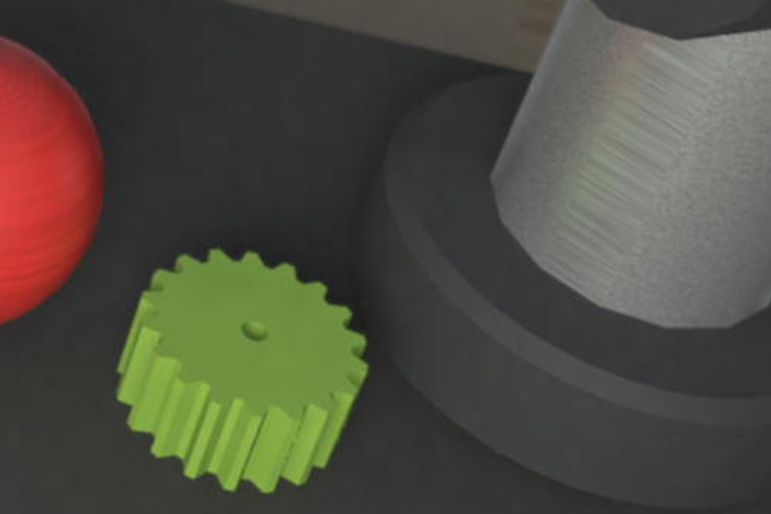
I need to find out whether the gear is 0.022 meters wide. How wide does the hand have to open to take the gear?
approximately 0.05 meters
